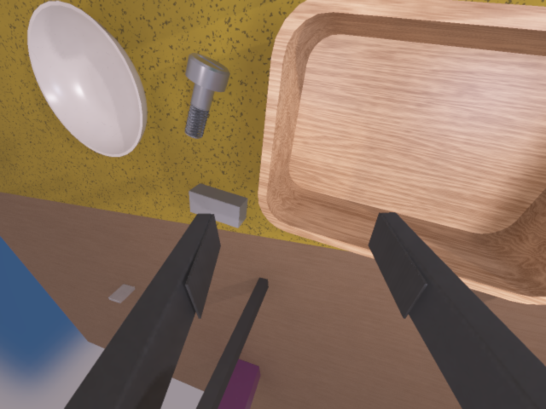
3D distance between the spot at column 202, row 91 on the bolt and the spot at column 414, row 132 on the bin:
19.6 centimetres.
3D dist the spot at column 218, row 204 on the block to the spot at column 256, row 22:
18.7 centimetres.
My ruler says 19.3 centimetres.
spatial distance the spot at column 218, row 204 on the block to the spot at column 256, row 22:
19.3 centimetres.
